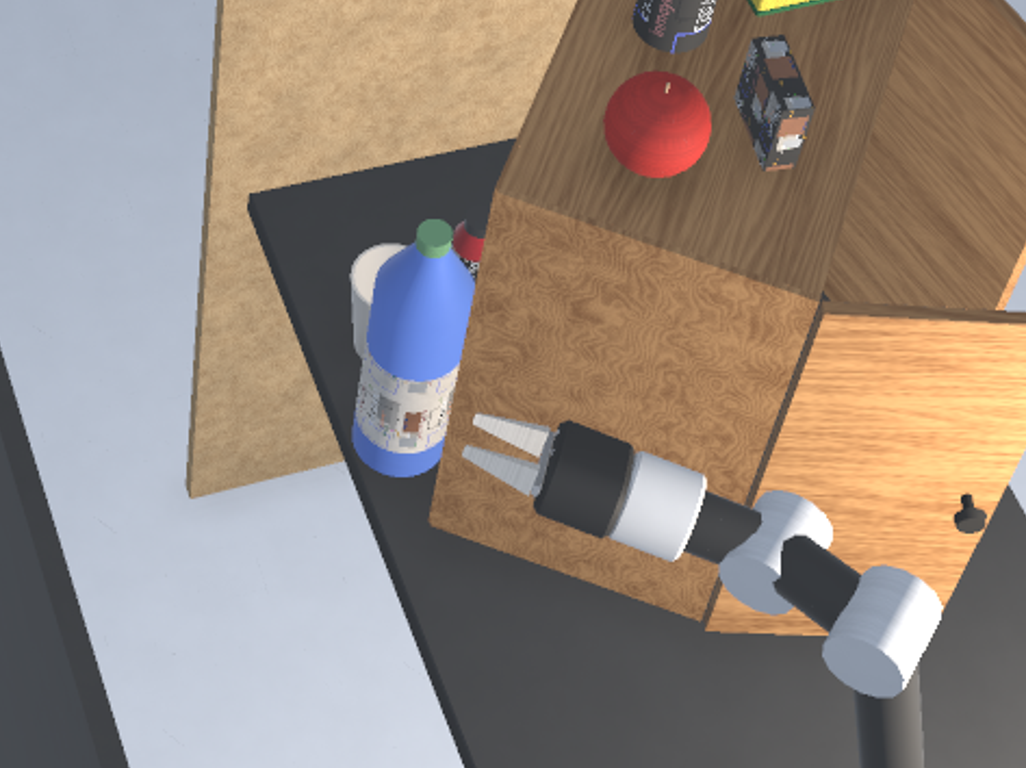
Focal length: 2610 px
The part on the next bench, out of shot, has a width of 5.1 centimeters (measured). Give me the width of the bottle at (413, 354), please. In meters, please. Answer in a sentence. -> The width across the bottle at (413, 354) works out to 0.08m.
